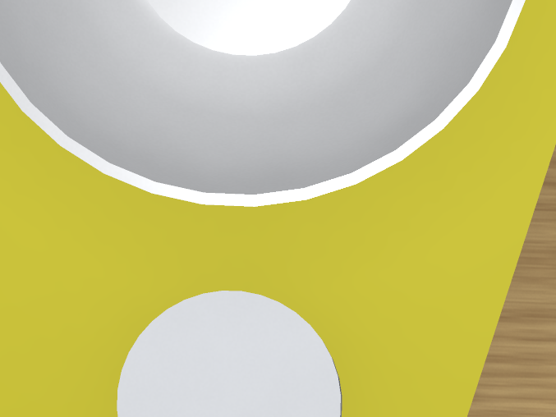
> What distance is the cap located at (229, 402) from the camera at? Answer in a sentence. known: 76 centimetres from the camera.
Relative to the camera, the cap located at (229, 402) sits at a depth of 76 centimetres.
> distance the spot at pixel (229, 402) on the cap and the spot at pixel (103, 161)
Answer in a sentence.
Going straight from the spot at pixel (229, 402) on the cap to the spot at pixel (103, 161) covers 6.5 centimetres.
